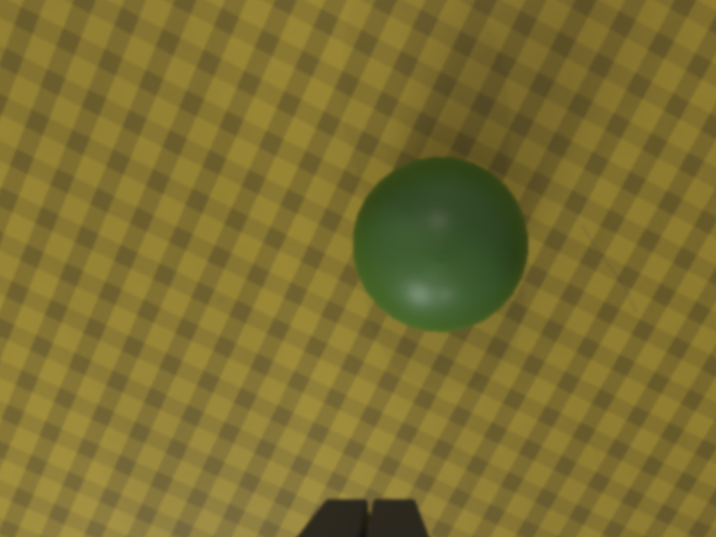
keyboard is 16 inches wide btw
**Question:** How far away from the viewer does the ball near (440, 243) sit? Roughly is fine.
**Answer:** about 9 inches

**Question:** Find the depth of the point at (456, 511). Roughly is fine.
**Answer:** about 13 inches

